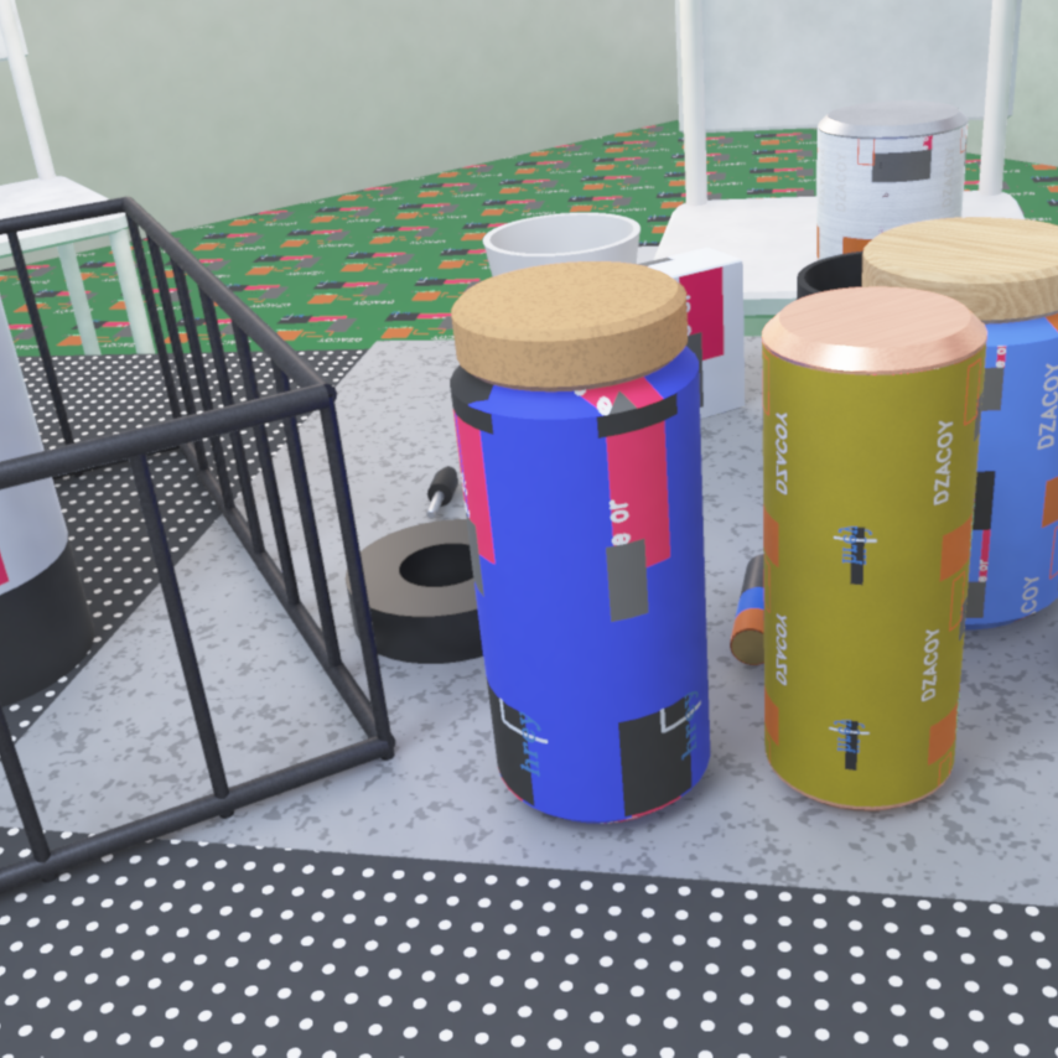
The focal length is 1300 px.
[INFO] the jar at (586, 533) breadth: 59 mm.
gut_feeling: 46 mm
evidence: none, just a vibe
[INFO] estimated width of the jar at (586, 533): 59 mm.
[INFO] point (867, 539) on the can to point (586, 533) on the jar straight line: 68 mm.
